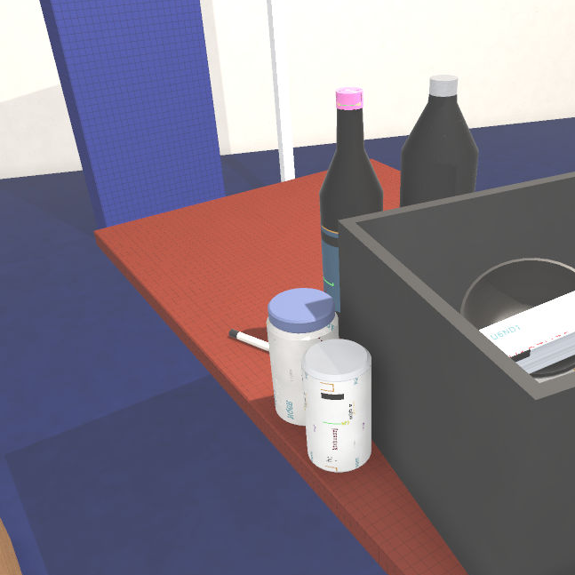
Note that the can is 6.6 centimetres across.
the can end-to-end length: 13.8 centimetres
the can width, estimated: 6.6 centimetres
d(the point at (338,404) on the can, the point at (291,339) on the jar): 9.2 centimetres
